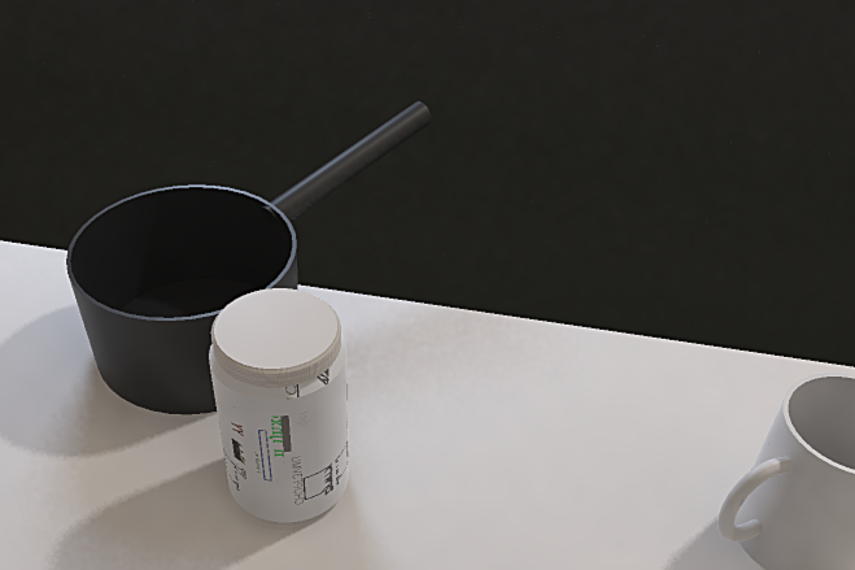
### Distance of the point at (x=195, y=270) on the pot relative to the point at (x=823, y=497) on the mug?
A string stretched from the point at (x=823, y=497) on the mug to the point at (x=195, y=270) on the pot would measure 52cm.

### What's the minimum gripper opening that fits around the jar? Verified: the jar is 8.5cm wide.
The jar has a width of 8.5cm.

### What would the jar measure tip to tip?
The overall length of the jar works out to 16.4cm.

